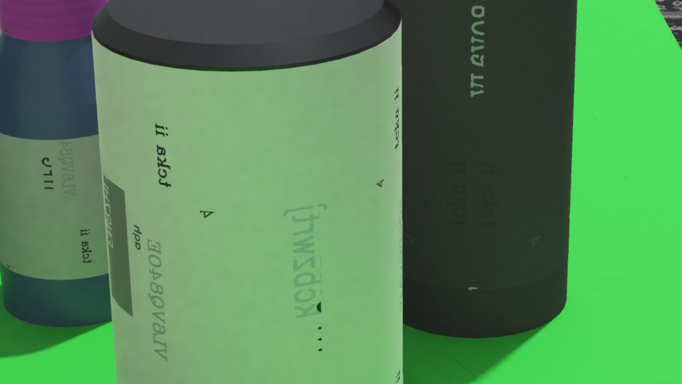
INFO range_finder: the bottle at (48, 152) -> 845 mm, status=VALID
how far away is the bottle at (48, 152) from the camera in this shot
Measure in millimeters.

845 mm.

